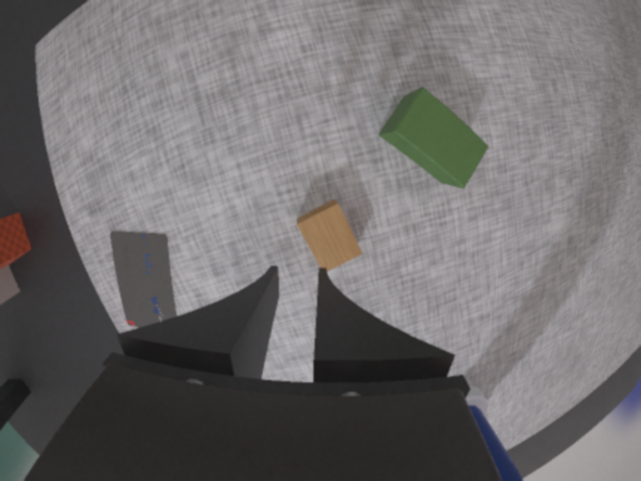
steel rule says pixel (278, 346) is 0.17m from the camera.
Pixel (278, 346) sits 0.17m from the camera.
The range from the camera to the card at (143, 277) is 0.15m.
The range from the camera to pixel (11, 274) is 0.73m.
